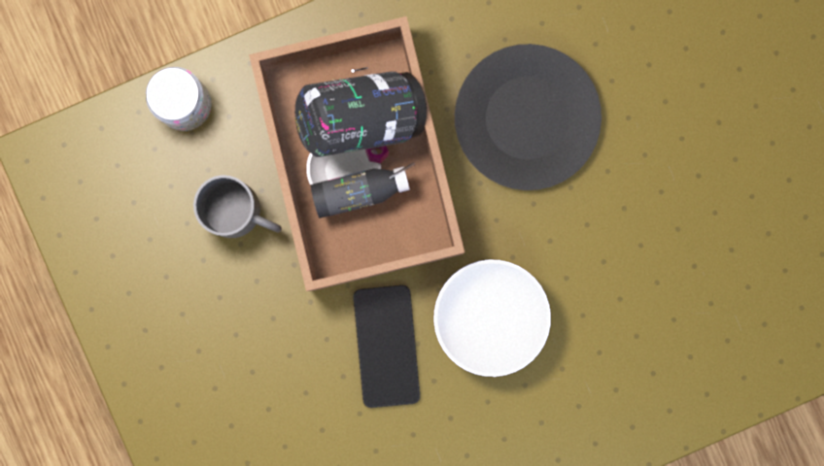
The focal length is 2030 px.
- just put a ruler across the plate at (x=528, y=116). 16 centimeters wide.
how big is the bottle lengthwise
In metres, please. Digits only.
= 0.1
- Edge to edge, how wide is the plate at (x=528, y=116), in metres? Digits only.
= 0.16
